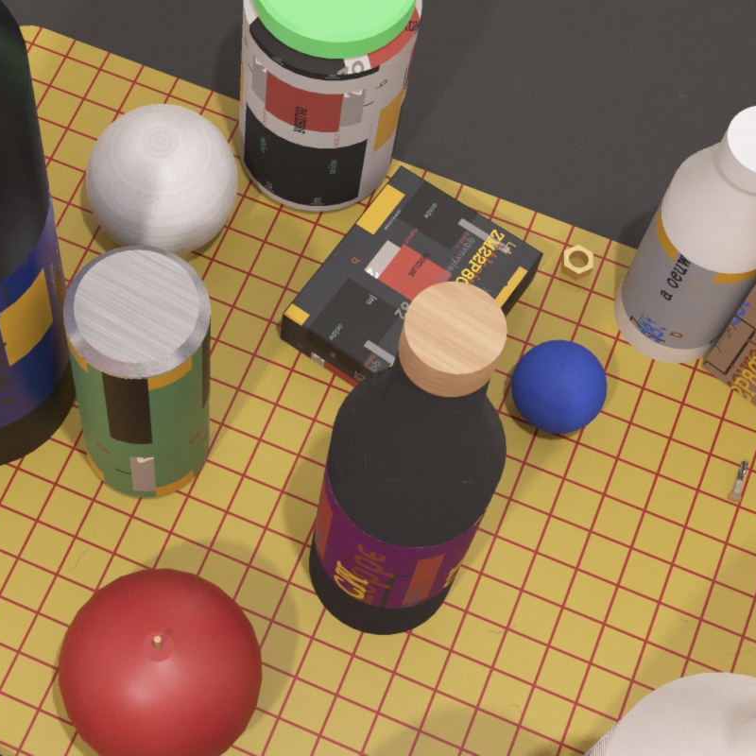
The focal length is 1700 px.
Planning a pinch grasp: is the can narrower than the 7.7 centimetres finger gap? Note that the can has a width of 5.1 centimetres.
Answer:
yes
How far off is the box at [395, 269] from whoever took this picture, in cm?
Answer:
about 74.1 centimetres
